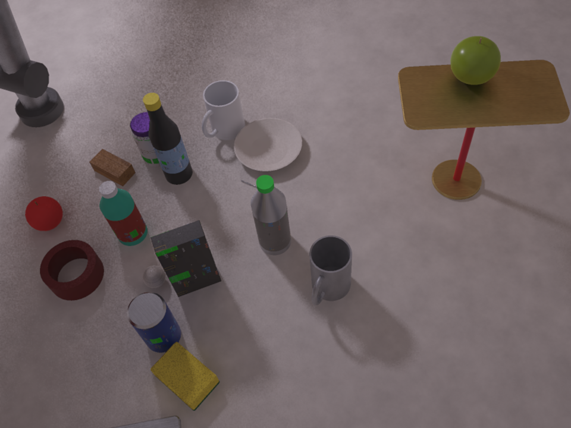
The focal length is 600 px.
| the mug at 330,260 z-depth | 112.5 cm |
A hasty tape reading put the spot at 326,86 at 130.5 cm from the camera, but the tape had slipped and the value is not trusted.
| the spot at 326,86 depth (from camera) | 140.5 cm |
